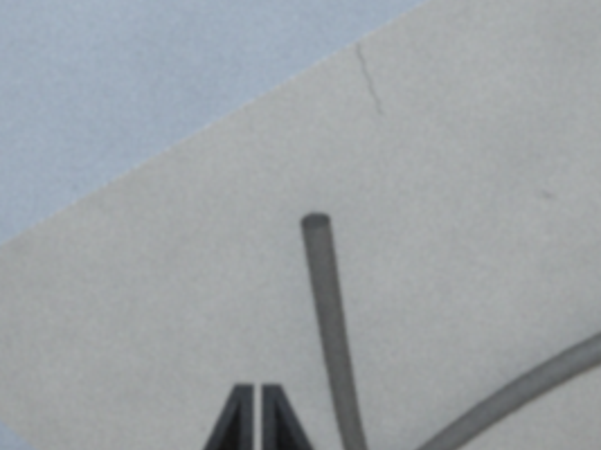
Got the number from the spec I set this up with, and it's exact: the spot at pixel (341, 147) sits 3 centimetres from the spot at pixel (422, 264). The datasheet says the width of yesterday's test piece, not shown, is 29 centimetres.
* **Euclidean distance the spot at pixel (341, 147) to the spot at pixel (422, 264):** 3 centimetres.
